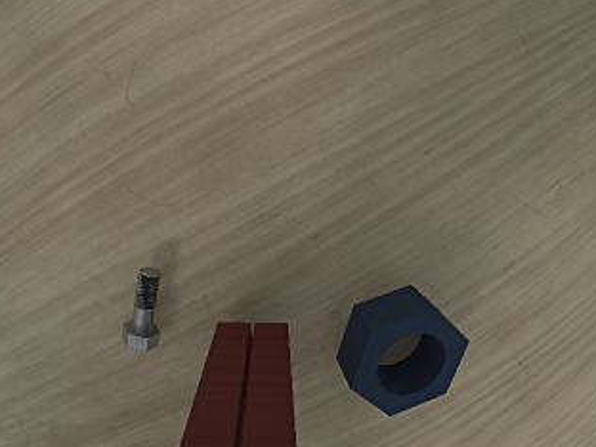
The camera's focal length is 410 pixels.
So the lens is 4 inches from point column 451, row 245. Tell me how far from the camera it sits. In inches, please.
4 inches
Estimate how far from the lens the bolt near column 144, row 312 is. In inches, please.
3 inches
